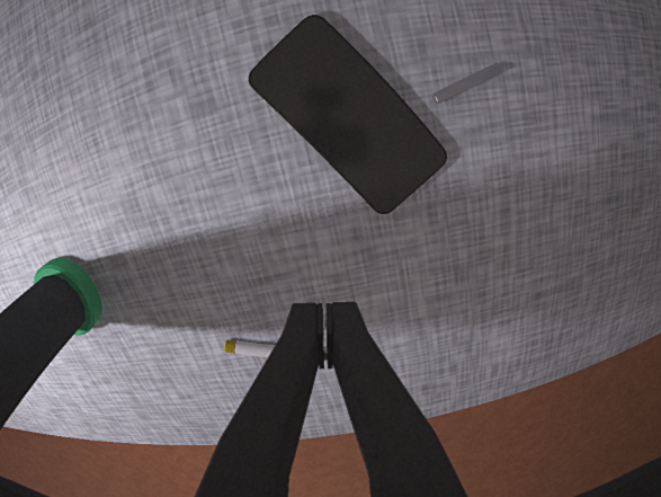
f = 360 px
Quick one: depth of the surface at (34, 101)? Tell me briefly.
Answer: 24.1 centimeters.
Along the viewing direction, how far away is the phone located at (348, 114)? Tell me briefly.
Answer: About 25.5 centimeters.
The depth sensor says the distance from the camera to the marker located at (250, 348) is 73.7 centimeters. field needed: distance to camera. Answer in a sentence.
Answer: The camera is 73.7 centimeters from the marker located at (250, 348).
